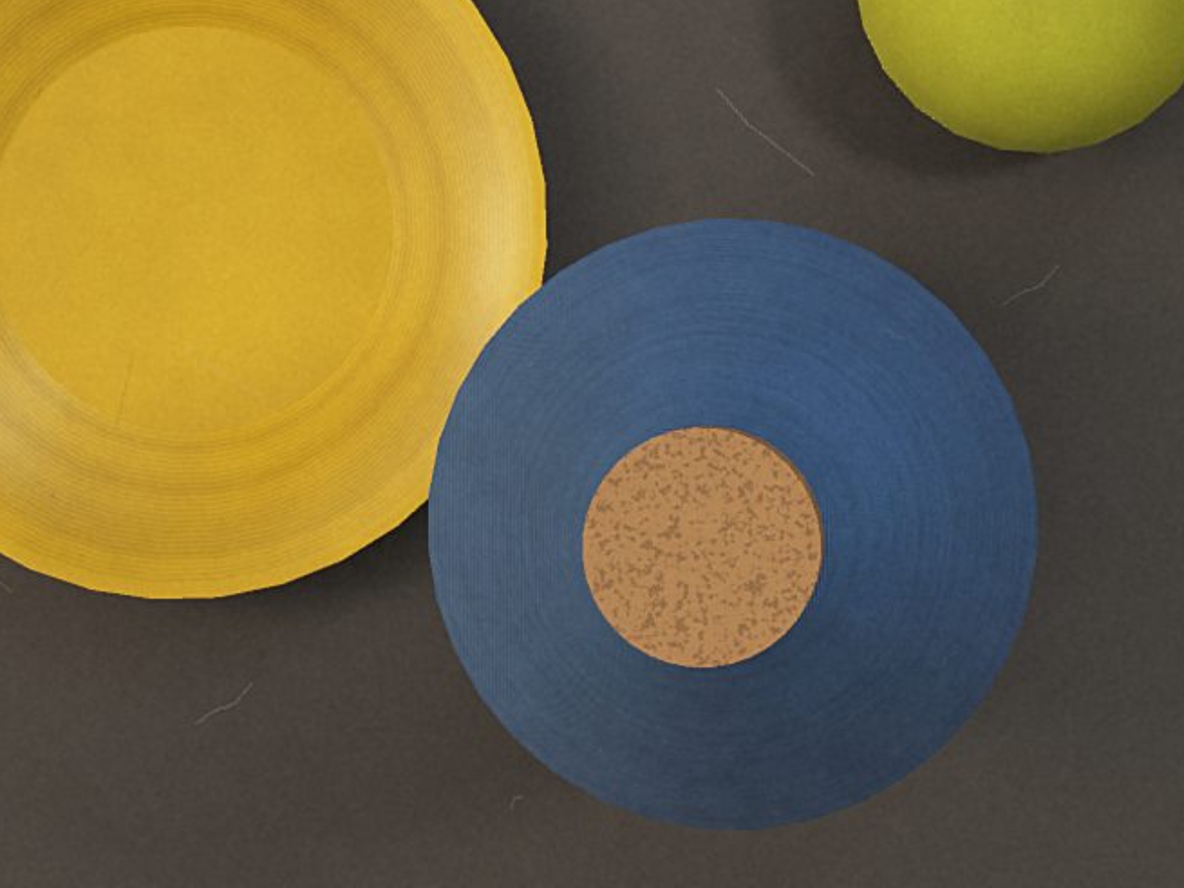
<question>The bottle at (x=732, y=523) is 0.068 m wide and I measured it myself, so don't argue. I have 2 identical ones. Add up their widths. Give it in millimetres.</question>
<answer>136 mm</answer>
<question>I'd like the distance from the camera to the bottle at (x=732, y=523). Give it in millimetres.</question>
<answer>416 mm</answer>
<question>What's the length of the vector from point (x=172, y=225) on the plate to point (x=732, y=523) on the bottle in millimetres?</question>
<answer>263 mm</answer>
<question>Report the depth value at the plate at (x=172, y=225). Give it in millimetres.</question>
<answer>662 mm</answer>
